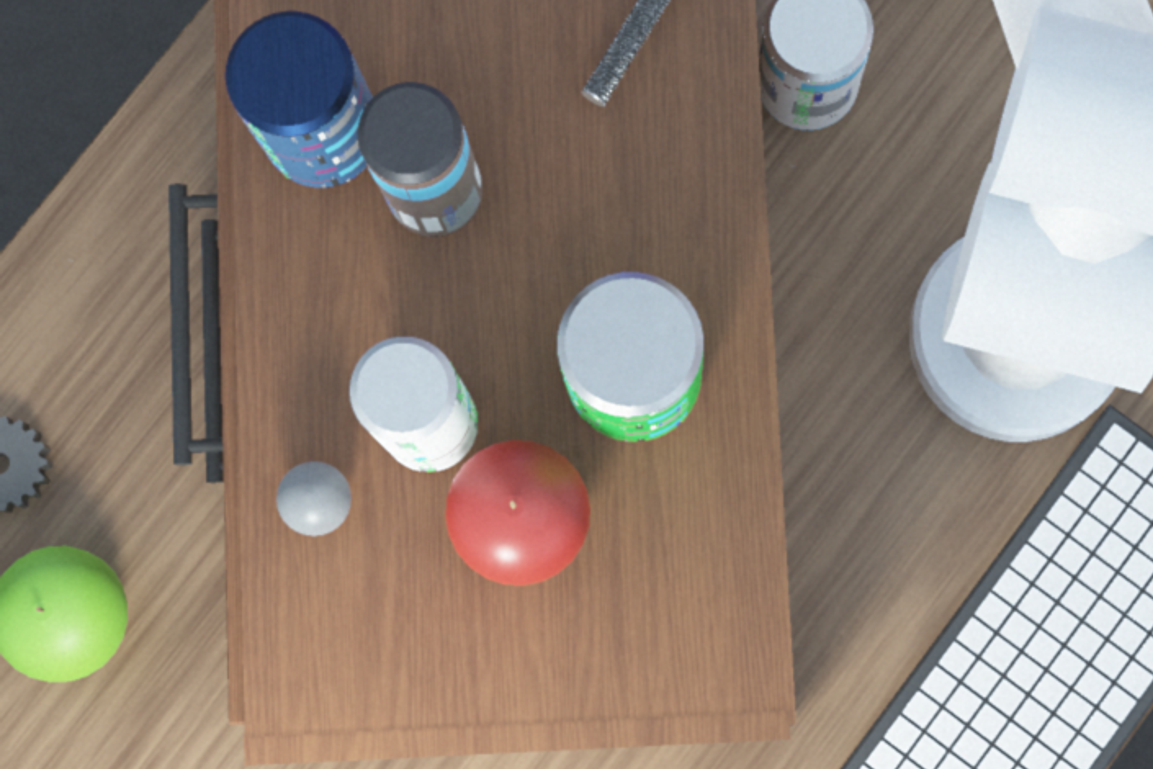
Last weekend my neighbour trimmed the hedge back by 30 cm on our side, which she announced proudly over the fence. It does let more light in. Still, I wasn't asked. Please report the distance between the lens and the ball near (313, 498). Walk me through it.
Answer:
True size ≈ 3.9 cm
Opposite edges: (277, 498), (350, 498)
Apparent size = 350 - 277 = 73 px
Focal length ≈ 2370 px
Depth = focal length × true size / apparent size = 2370 × 3.9 / 73 = 126.6 cm
